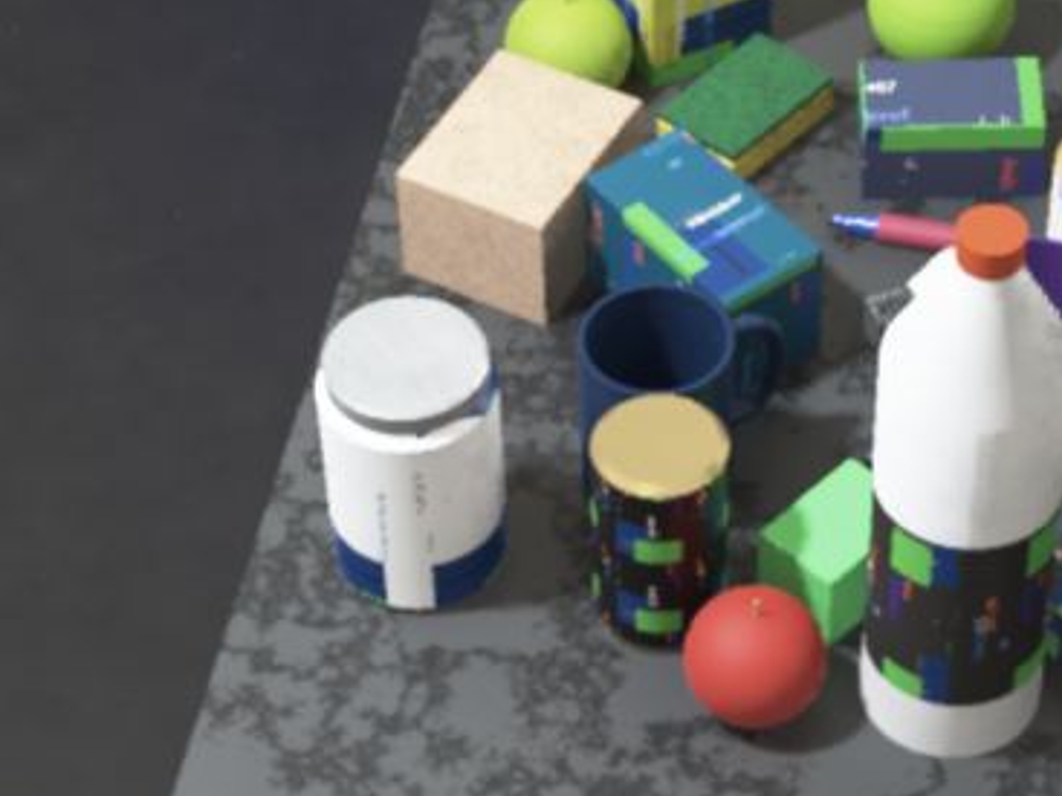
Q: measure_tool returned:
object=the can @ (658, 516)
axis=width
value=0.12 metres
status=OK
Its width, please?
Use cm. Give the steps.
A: Real size: about 12.0 cm (from the question)
There's nothing to calculate: the width is 12.0 cm.
